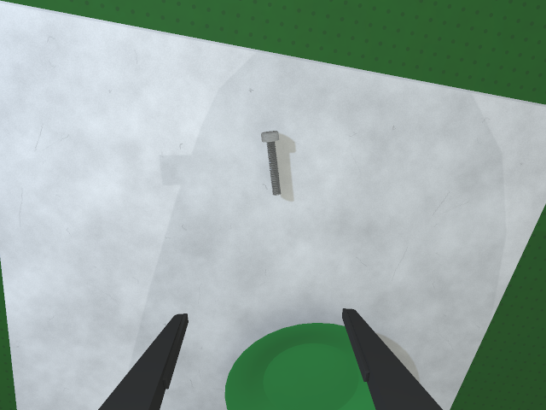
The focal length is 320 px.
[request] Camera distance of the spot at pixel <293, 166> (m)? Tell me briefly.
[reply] 0.295 m.
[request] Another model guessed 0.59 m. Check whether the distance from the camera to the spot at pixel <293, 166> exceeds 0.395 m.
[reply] nope
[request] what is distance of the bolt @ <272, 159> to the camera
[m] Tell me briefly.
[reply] Looks like 0.282 m.
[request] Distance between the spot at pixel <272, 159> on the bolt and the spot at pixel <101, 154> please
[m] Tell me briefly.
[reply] Roughly 0.154 m.
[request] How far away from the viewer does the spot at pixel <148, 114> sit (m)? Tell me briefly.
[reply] Roughly 0.279 m from the viewpoint.
